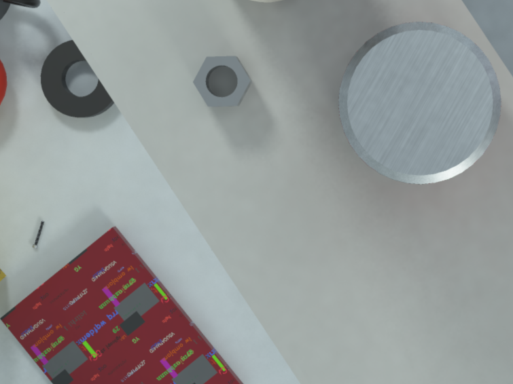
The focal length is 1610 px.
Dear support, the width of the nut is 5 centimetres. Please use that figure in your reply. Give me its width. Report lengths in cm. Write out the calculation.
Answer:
True size ≈ 5.0 cm (from the question)
No estimate is needed, so the answer is 5.0 cm.
